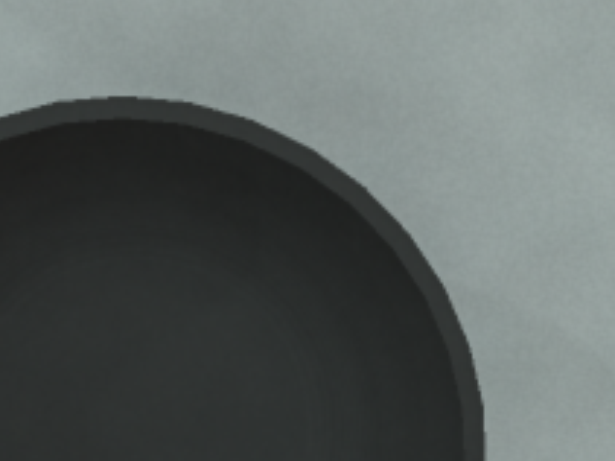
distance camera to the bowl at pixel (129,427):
177 millimetres
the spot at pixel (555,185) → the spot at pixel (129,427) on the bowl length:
78 millimetres
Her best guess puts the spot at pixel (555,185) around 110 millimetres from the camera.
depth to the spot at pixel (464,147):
182 millimetres
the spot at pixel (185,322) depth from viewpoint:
177 millimetres
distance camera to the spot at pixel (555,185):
183 millimetres
